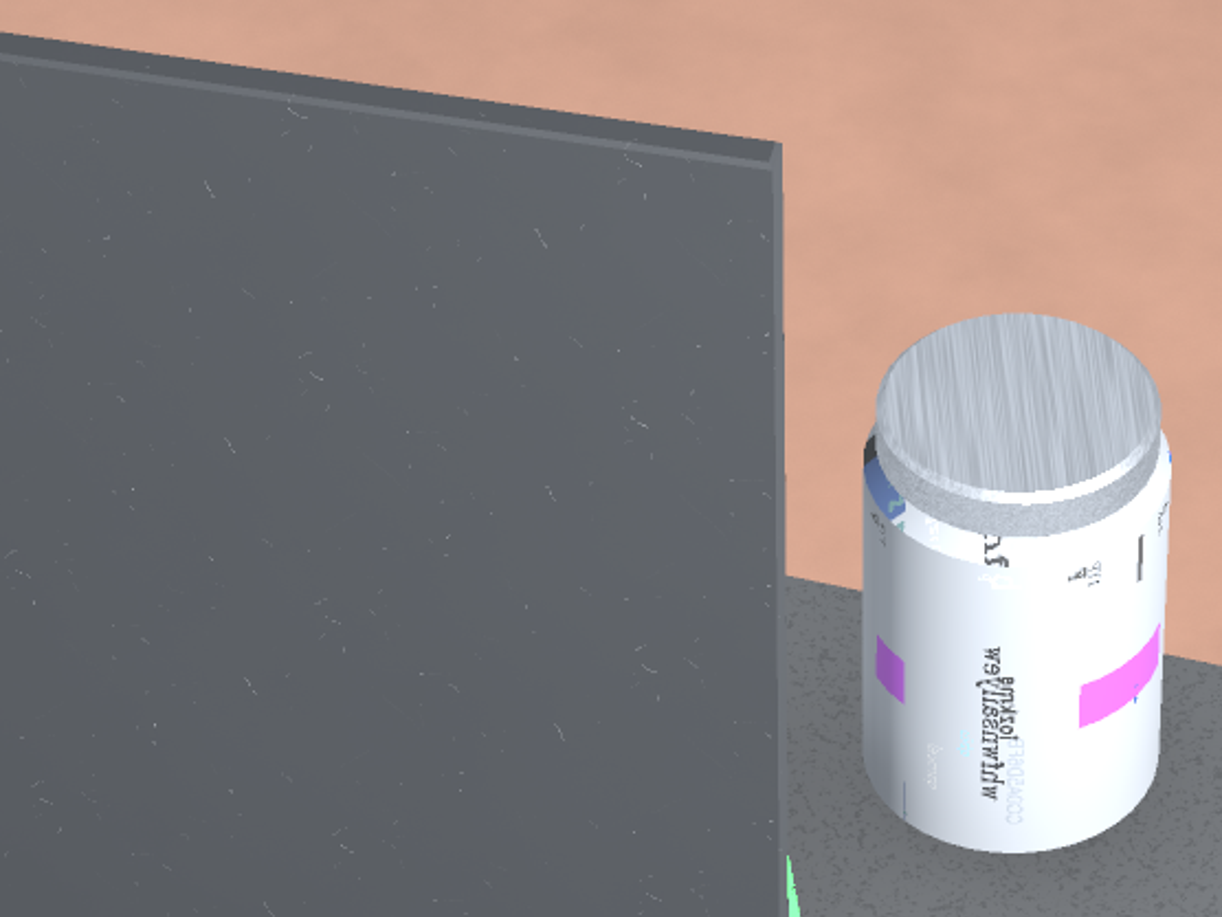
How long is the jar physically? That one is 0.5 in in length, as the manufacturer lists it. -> About 0.5 feet, going by the photo. Is 0.5 in a typo?
